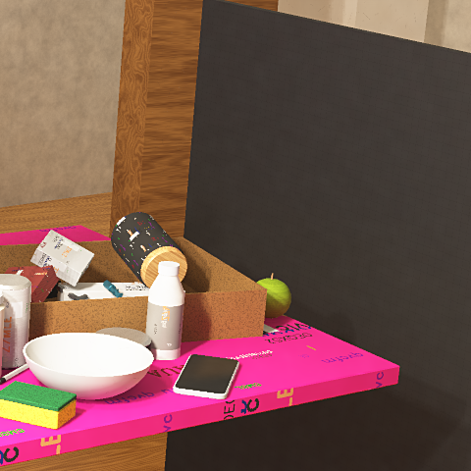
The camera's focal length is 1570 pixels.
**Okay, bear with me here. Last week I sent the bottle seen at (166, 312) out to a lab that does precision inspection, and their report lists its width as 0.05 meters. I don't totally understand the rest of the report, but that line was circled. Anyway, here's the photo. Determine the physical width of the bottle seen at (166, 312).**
Using the given value, 0.05 meters.

